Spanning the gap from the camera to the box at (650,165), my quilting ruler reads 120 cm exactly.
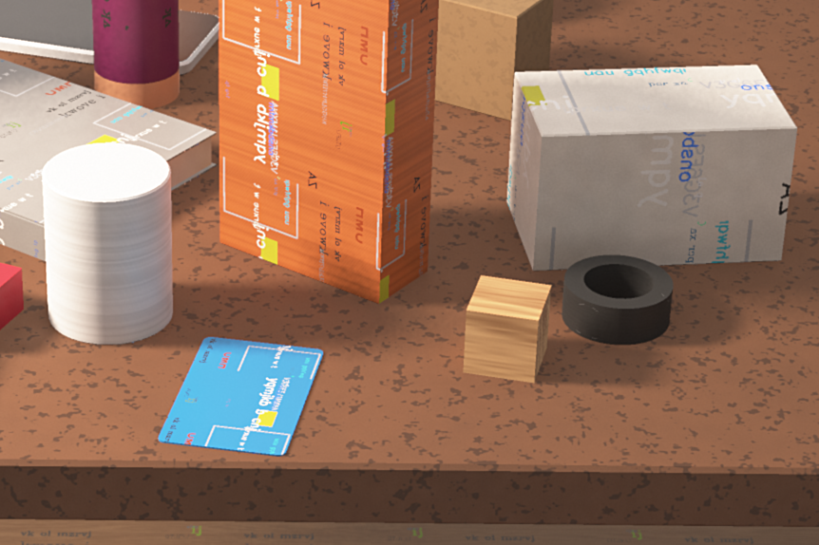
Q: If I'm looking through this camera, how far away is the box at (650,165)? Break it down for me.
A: Distance from the camera = 120.0 cm (given)
No estimate is needed, so the answer is 120.0 cm.
